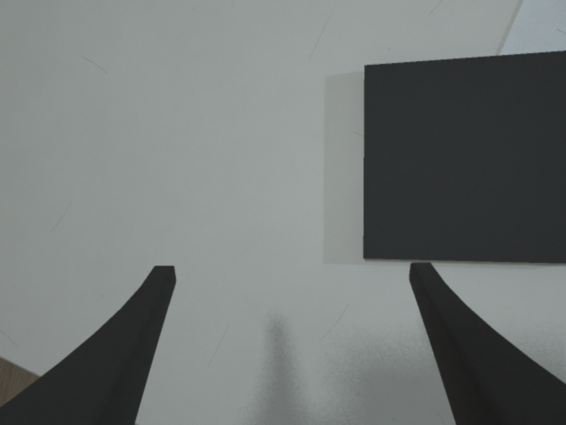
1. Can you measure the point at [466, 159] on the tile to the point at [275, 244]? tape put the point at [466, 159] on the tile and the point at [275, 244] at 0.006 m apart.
0.006 m can't be right. It looks like about 0.099 m.
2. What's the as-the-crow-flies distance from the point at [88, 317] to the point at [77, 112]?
0.116 m
